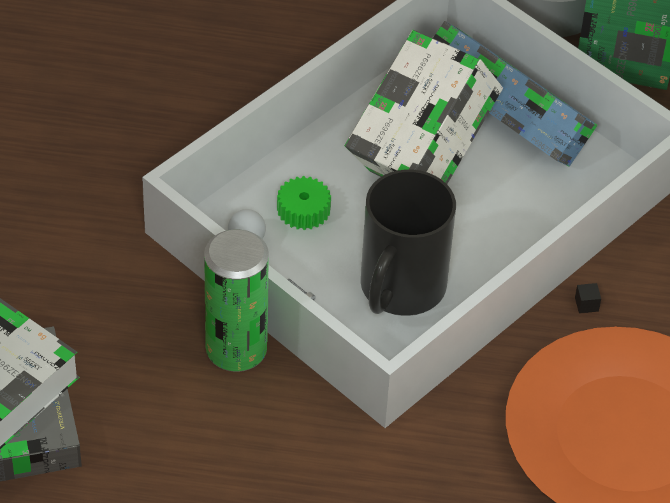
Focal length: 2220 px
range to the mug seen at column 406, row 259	1.89 m
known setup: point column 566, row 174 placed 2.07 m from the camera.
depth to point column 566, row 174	2.07 m
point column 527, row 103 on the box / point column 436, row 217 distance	0.18 m
